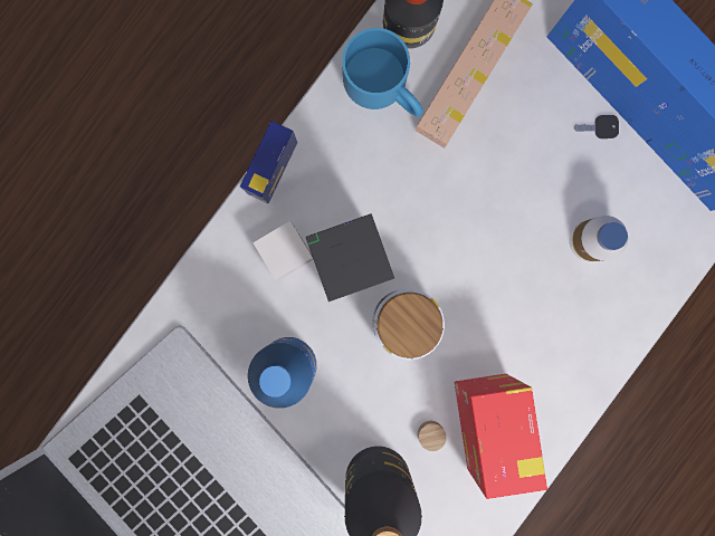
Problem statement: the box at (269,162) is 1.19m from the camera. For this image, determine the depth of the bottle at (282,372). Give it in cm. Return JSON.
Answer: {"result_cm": 105.3}
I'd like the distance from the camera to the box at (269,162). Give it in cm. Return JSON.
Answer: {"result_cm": 119}
